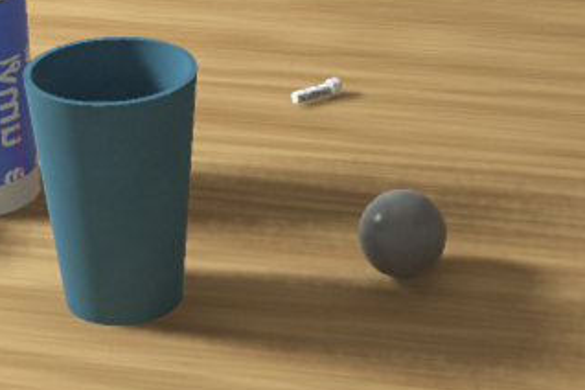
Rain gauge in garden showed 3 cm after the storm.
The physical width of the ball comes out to 3.8 cm.
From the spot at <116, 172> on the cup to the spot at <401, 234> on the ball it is 13.3 cm.
